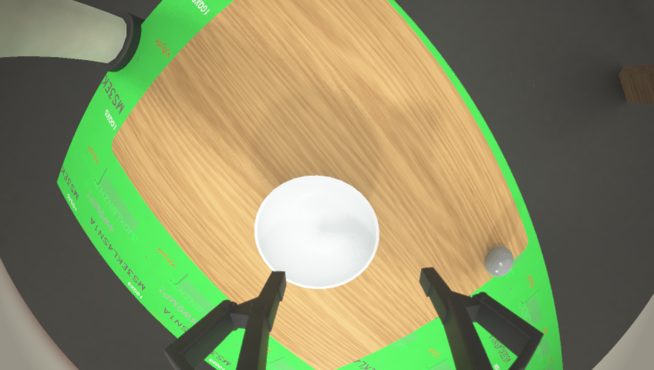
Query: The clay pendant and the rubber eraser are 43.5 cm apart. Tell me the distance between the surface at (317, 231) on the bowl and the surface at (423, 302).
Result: 18.9 cm.
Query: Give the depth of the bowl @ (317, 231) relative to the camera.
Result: 29.2 cm.
